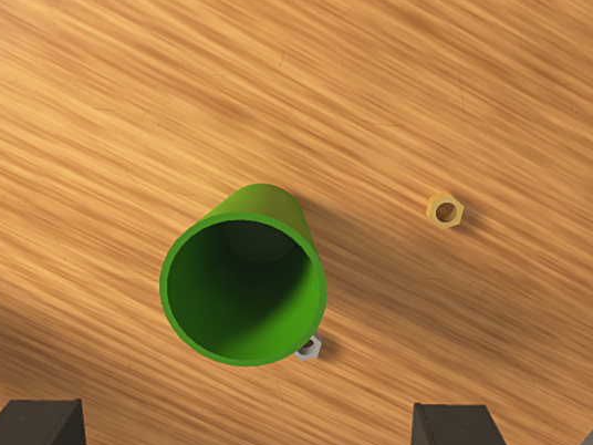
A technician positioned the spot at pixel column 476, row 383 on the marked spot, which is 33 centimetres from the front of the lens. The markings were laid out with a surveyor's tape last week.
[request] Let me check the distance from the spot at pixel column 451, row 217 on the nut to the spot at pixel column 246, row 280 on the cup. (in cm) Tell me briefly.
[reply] Straight line: 11.2 centimetres.
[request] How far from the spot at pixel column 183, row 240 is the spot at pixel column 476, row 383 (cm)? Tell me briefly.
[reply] I get 20.6 centimetres.
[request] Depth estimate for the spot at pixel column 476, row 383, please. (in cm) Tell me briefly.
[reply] 33 centimetres, going by the figure you gave.
